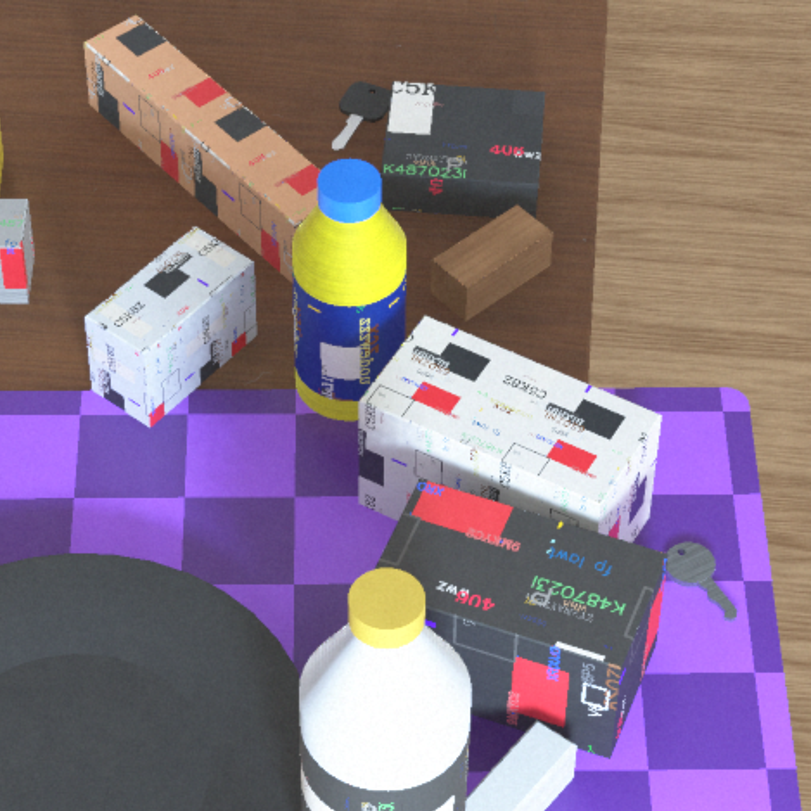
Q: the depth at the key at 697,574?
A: 1366 millimeters.
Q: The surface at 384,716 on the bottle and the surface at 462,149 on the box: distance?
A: 479 millimeters.
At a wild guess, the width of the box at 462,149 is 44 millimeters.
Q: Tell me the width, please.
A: 83 millimeters.
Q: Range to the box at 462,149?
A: 1522 millimeters.
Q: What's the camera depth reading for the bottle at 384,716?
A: 1121 millimeters.
